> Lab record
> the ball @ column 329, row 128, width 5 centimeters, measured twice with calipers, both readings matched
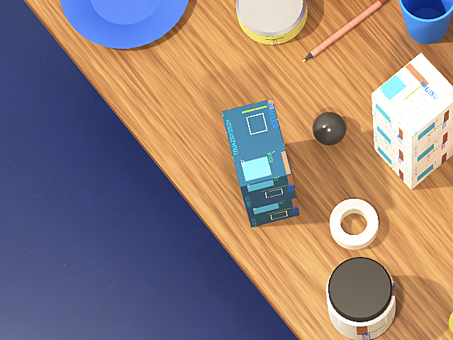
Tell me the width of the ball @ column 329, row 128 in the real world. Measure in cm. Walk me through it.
Real span = 5.0 cm, as given
So the width is 5.0 cm.
